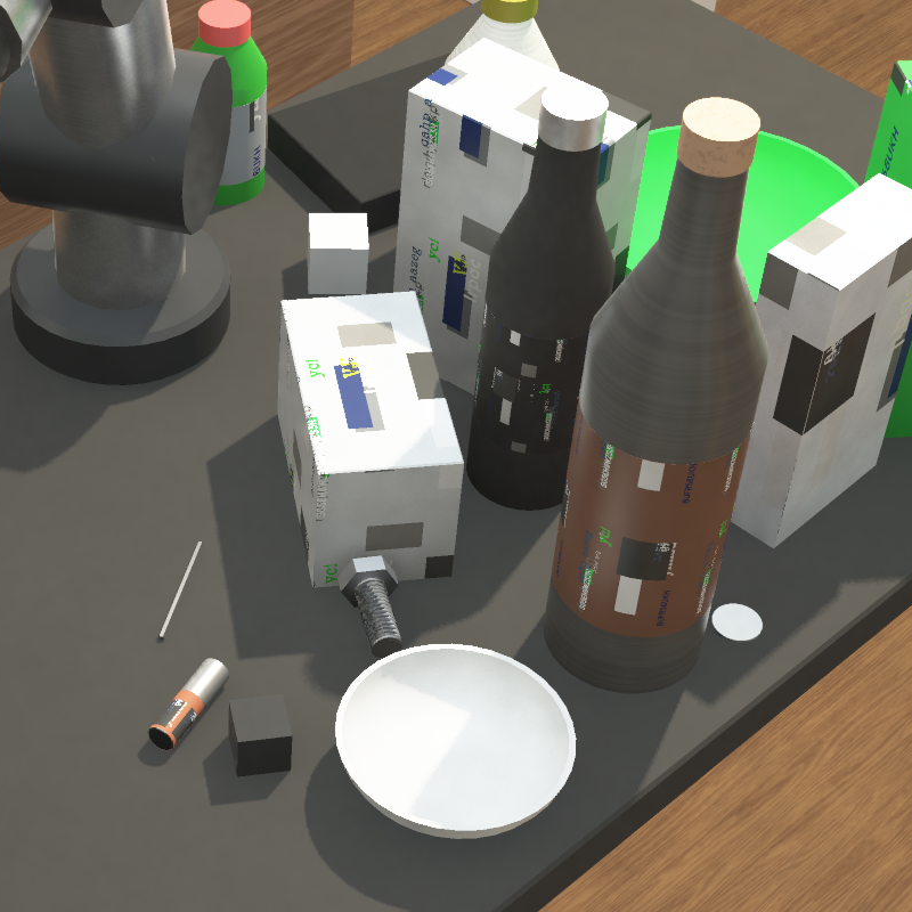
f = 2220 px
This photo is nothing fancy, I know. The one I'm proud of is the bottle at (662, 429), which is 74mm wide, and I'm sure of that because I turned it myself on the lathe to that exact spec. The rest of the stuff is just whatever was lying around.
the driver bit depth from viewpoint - 1095mm.
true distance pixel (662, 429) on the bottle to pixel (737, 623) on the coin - 184mm.
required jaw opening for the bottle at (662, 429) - 74mm.
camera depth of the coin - 1080mm.
